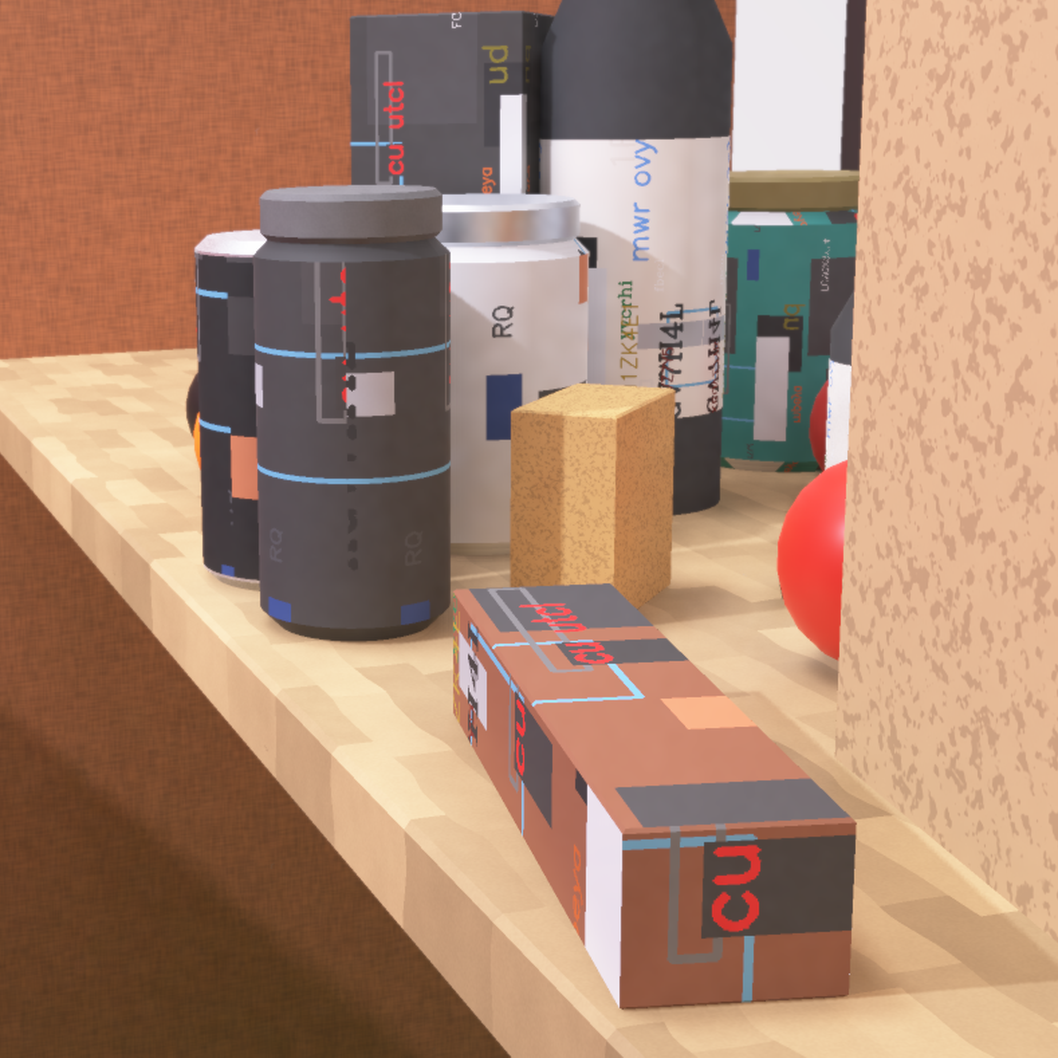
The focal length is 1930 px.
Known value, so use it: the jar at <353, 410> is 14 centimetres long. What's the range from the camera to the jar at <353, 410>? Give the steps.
True span ≈ 14.0 cm (as stated)
Endpoints: (351, 185), (351, 640)
Apparent span = 640 - 185 = 455 px
Distance = focal length * true span / apparent span = 1930 * 14.0 / 455 = 59.4 cm
